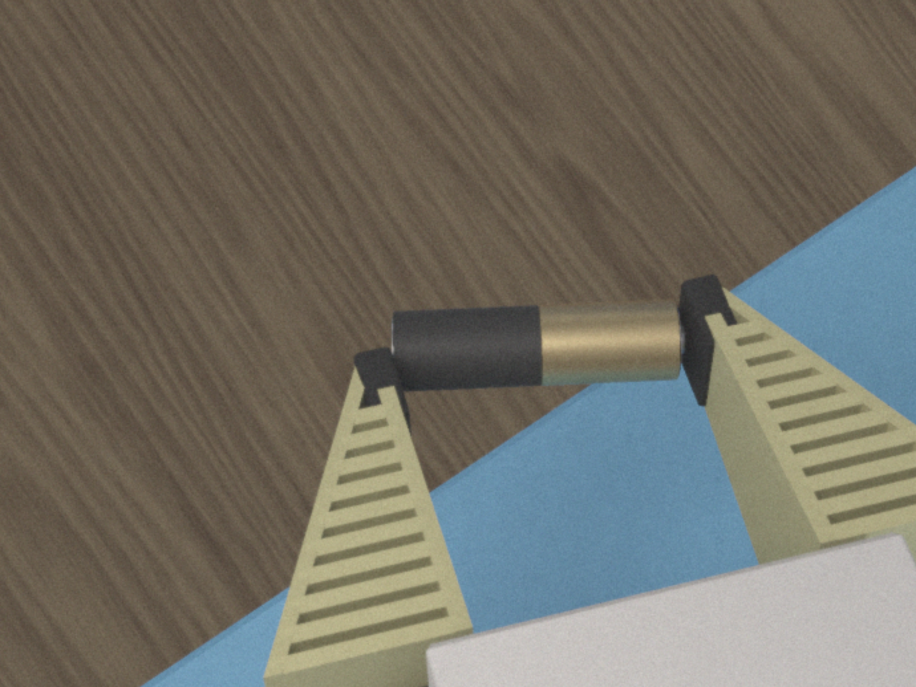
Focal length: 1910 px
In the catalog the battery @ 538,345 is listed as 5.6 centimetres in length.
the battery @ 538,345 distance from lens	36.7 centimetres
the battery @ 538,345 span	5.6 centimetres
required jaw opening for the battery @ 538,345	1.5 centimetres
